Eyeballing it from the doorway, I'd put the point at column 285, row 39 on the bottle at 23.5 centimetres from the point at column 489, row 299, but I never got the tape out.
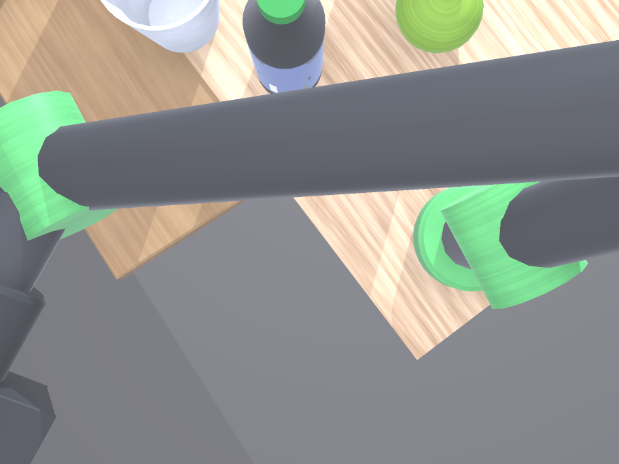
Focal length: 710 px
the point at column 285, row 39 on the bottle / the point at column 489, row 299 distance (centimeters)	21.2
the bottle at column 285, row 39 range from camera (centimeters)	45.8
